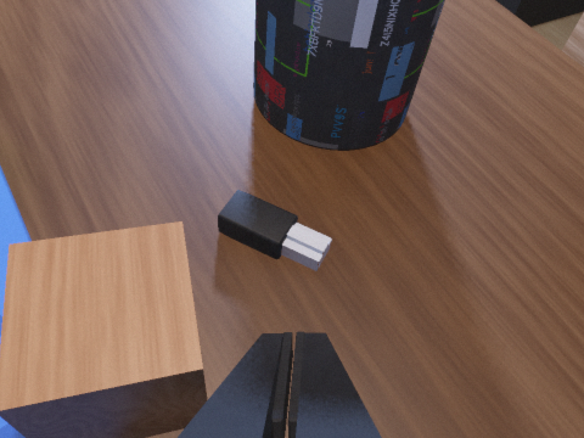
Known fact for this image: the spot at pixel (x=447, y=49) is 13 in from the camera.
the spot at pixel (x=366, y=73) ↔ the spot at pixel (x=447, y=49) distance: 5 in
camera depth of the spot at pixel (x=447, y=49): 13 in
